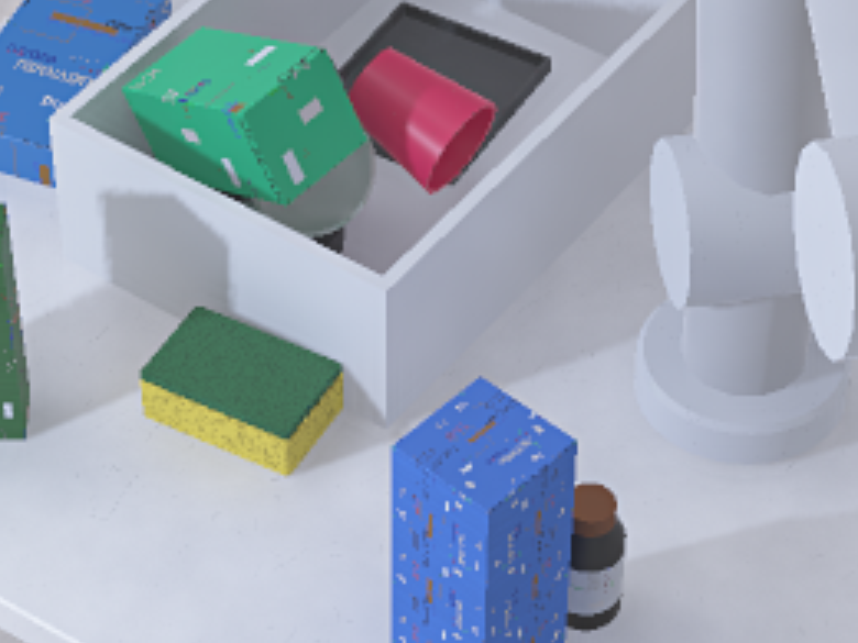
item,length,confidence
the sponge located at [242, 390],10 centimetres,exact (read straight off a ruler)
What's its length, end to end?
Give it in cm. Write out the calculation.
Actual size = 10.0 cm (from the question)
So the length is 10.0 cm.
